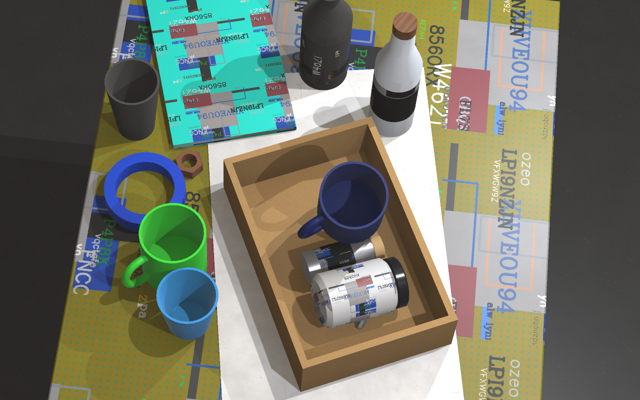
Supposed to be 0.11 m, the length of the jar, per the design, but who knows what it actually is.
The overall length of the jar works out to 0.12 m.
